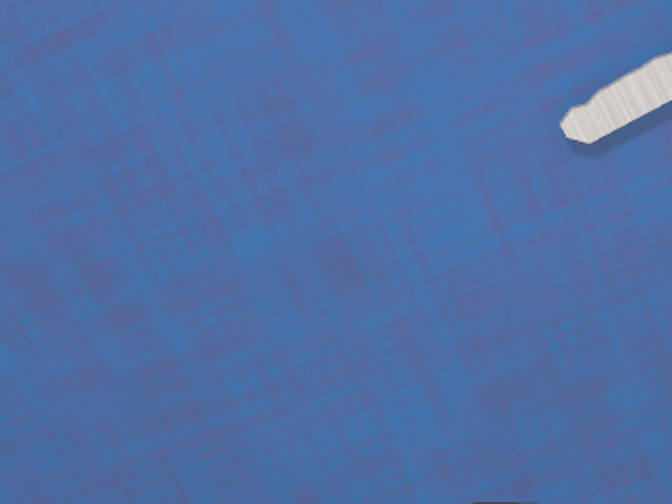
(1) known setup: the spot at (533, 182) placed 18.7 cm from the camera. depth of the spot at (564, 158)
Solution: Roughly 18.5 cm
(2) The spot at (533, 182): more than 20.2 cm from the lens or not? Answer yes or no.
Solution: No
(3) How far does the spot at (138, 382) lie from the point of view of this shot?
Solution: Roughly 20.9 cm
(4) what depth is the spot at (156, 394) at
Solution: Roughly 20.9 cm
